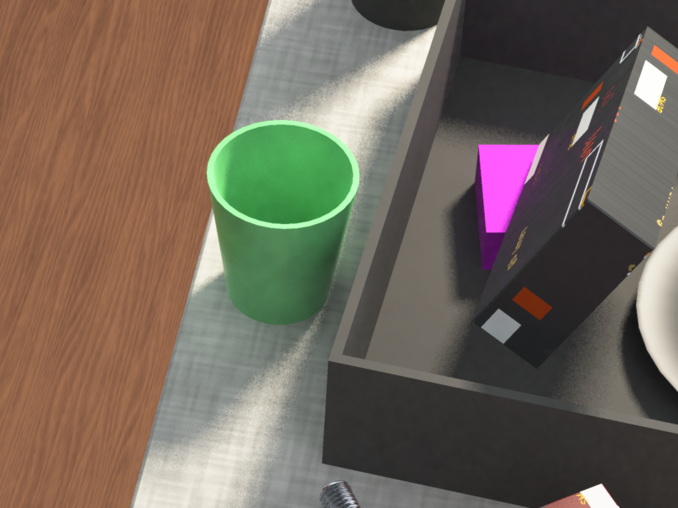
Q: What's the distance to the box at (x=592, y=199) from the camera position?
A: 1.43 m
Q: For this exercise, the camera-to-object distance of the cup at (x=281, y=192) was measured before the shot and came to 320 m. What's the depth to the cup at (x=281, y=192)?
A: I think there's been a mix-up: it looks like 1.58 m, not 320 m.
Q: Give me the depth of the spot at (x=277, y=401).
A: 1.54 m
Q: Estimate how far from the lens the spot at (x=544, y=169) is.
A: 1.56 m
